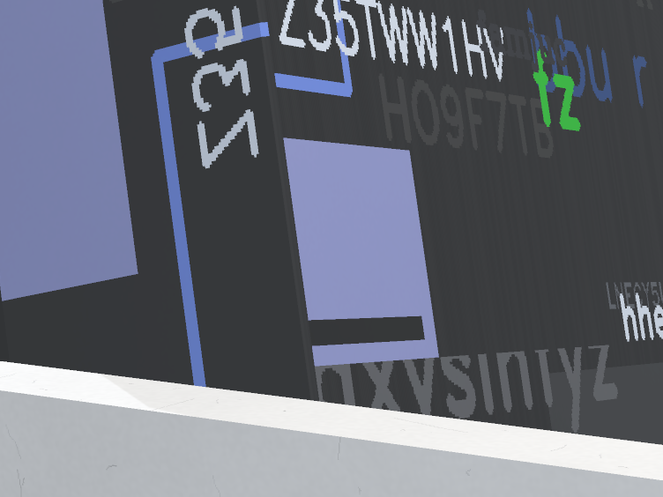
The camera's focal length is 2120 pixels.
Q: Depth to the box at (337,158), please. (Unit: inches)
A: Measured from the camera, the box at (337,158) is 11.5 inches away.
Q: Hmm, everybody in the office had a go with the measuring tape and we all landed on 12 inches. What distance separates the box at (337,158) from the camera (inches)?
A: The box at (337,158) sits 12 inches from the camera.
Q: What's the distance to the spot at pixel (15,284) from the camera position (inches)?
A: The z-distance from the camera to the spot at pixel (15,284) is 12.5 inches.
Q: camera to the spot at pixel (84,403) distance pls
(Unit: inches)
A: The distance between the lens and the spot at pixel (84,403) is 9.1 inches.
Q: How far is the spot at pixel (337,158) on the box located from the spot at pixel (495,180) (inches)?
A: A string stretched from the spot at pixel (337,158) on the box to the spot at pixel (495,180) would measure 2 inches.
